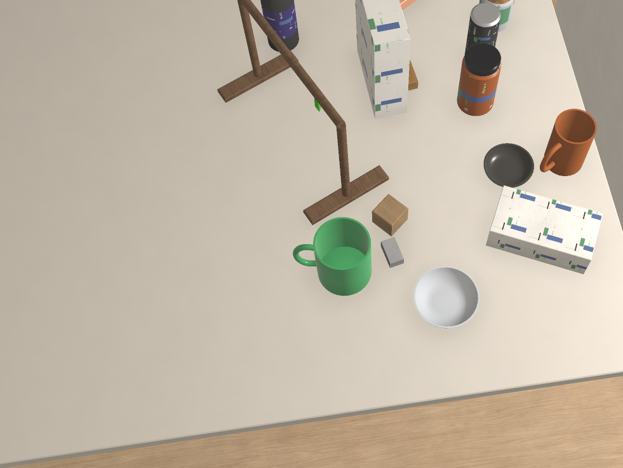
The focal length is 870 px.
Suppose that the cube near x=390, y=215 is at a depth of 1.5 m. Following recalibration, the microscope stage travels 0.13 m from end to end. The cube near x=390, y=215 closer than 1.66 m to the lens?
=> Yes
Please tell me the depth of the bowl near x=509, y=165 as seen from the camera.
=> 1.57 m from the camera.
